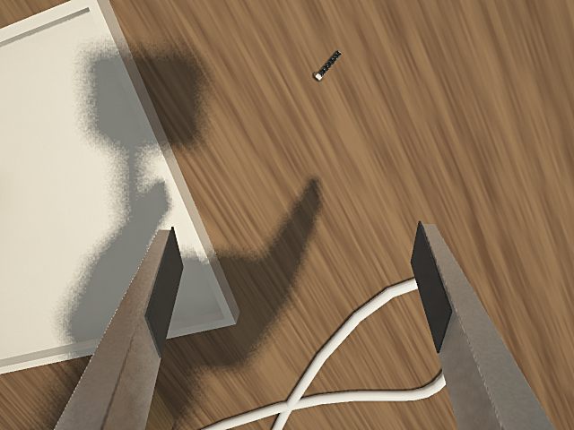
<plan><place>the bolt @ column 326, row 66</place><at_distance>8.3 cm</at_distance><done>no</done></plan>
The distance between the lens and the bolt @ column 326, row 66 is 21.9 cm.
